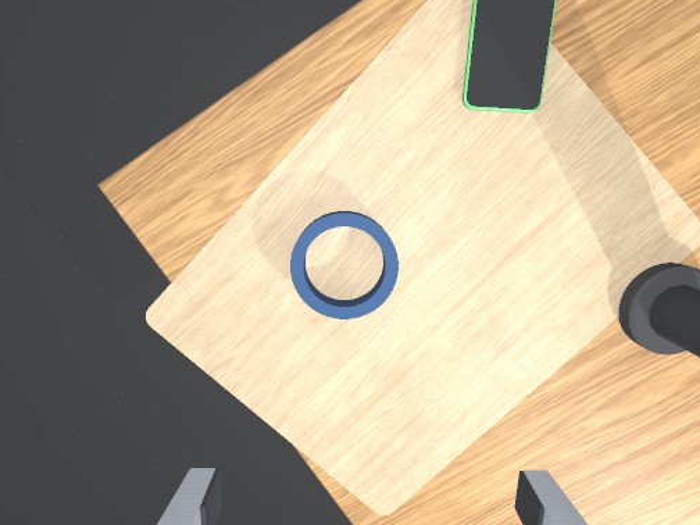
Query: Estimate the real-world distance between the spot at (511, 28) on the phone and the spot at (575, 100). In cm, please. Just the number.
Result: 8.7
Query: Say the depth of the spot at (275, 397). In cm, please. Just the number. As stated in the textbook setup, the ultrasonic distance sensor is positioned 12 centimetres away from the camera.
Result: 47.1
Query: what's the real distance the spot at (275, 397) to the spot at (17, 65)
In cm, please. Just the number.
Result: 105.2
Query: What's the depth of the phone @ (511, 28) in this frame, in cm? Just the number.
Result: 39.9
